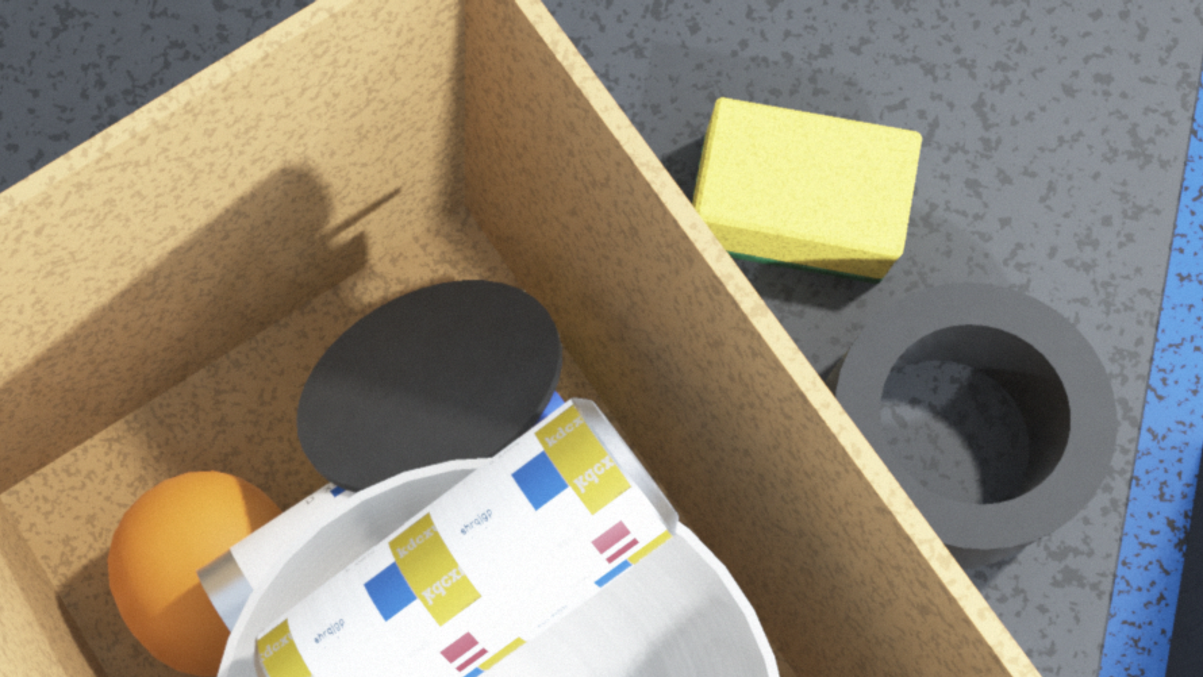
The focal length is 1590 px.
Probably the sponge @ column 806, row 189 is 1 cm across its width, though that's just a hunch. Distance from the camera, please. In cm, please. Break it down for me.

Actual span ≈ 9.0 cm
Edge pixels: (698, 173), (908, 210)
Span in the image = √((908 - 698)² + (210 - 173)²) = 213 px
Distance = focal length × actual span / span in the image = 1590 × 9.0 / 213 = 67.2 cm
